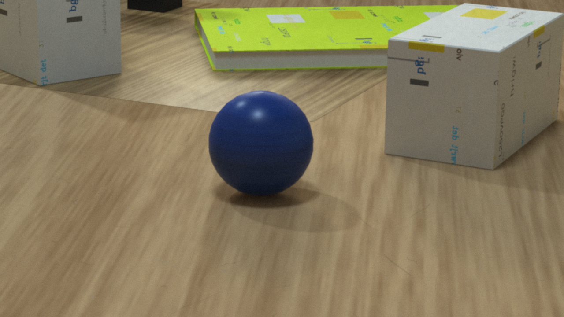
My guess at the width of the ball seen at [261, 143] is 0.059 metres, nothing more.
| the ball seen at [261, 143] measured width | 0.055 metres |
